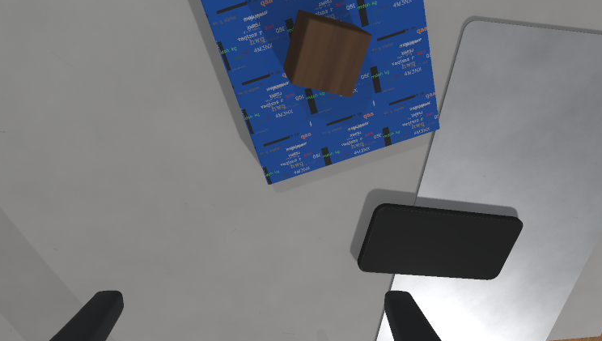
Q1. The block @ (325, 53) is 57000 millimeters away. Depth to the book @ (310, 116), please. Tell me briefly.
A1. Looks like 331 millimeters.

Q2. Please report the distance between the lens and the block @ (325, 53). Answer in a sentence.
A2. It looks closer to 269 millimeters, so I'd double-check that 57000 millimeters.

